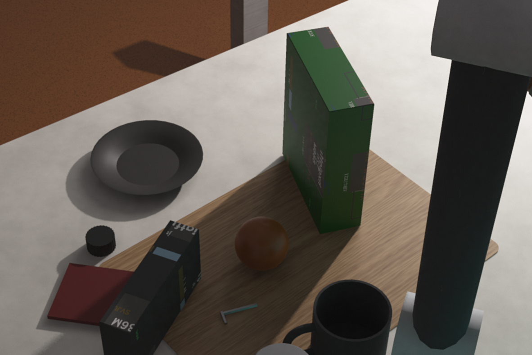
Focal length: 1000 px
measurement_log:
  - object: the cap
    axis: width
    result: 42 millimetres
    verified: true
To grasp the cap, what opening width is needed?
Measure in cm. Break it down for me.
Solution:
Actual size ≈ 4.2 cm (your figure)
No estimate is needed, so the answer is 4.2 cm.
